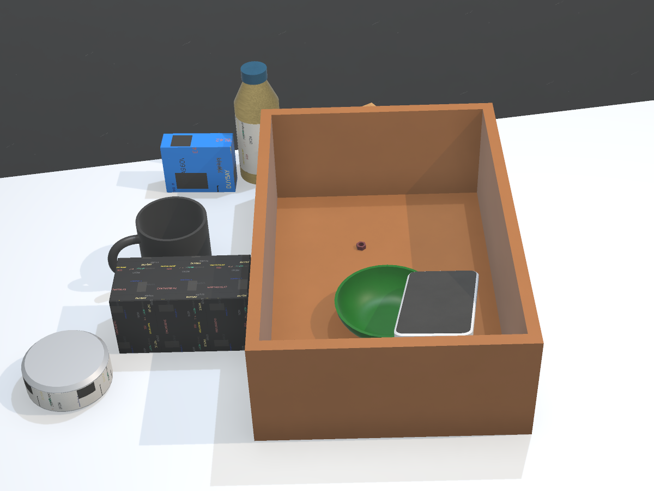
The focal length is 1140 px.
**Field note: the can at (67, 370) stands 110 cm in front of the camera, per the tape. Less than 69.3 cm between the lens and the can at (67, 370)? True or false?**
False

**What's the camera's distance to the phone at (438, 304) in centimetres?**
About 110.3 cm

